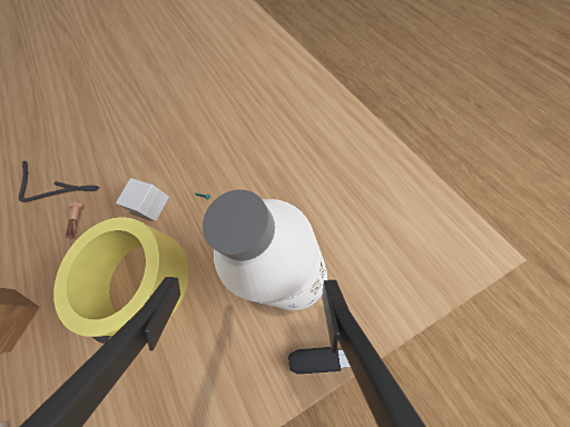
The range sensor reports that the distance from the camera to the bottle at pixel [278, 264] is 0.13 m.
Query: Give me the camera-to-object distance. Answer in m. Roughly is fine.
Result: 0.13 m.
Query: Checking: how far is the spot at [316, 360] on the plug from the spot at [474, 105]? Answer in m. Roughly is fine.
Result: 1.32 m.
